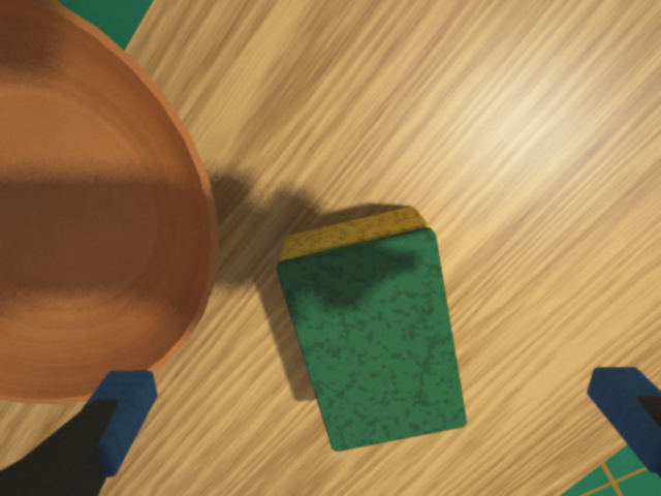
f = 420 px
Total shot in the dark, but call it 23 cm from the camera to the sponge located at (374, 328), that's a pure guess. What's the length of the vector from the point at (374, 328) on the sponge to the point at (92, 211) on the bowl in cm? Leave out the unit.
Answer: 13.9
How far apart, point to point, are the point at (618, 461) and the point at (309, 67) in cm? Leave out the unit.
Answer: 28.6
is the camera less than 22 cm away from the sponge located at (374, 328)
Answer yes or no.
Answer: yes
